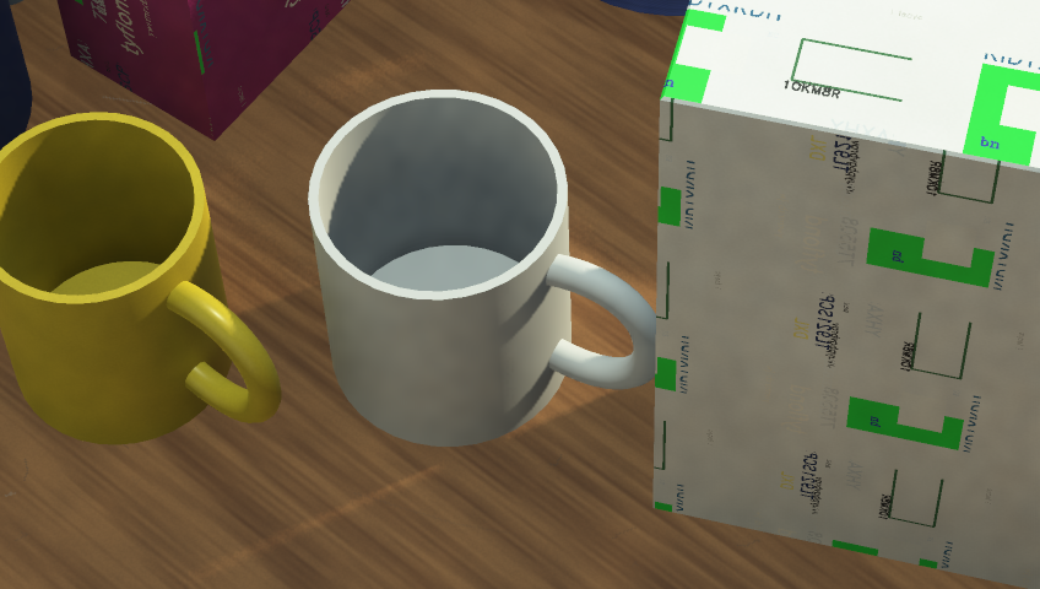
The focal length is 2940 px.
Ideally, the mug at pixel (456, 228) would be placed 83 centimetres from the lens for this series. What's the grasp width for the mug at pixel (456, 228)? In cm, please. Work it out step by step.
Depth ≈ 87.7 cm
Edges: (325, 311), (568, 222)
Span in the image = √((568 - 325)² + (311 - 222)²) = 259 px
Real span = depth · span in the image / focal length = 87.7 · 259 / 2940 = 7.7 cm
